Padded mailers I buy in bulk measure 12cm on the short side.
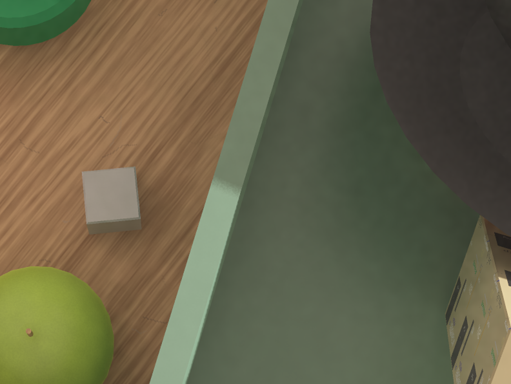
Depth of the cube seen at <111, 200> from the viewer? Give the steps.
True span ~ 2.7 cm
Edge pixels: (84, 203), (138, 197)
Apparent span = sqrt((138 - 84)**2 + (203 - 197)**2) = 54 px
Focal length ~ 1400 px
Depth = focal length * true span / apparent span = 1400 * 2.7 / 54 = 70.0 cm
